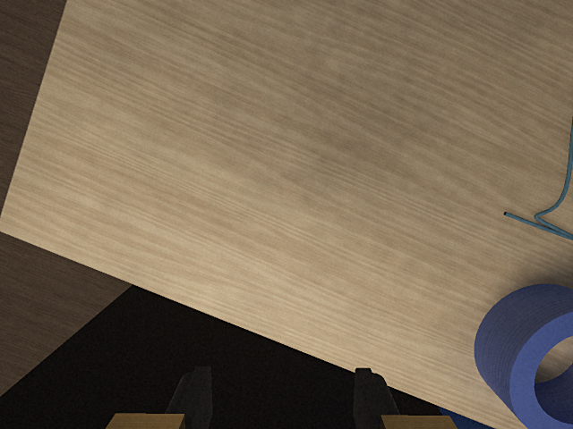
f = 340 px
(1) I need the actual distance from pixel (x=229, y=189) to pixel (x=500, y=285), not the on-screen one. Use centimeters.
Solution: 24.2
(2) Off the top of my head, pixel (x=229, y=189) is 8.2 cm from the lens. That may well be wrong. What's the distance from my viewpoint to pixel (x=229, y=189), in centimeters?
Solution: 27.6
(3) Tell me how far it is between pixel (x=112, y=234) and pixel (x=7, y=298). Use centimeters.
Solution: 111.8
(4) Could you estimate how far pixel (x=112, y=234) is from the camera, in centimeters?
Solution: 28.1
